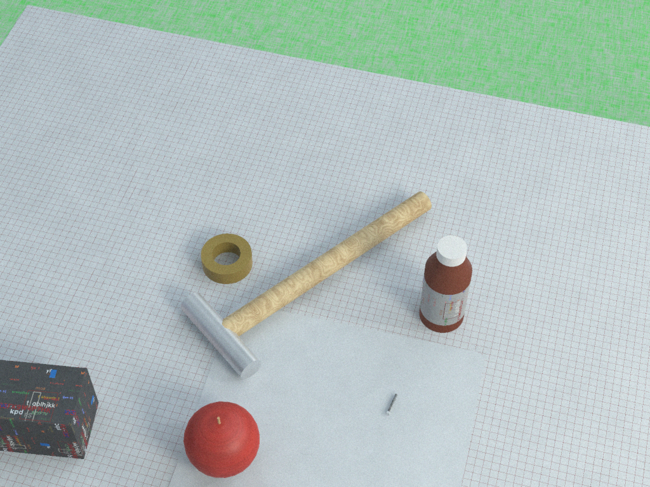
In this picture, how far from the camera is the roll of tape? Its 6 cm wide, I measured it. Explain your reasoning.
Physical size = 6.0 cm (as stated)
Opposite edges: (202, 261), (251, 255)
Size in pixels = √((251 - 202)² + (261 - 255)²) = 49 px
Focal length ≈ 1100 px
Depth = focal length × physical size / size in pixels = 1100 × 6.0 / 49 = 134.7 cm
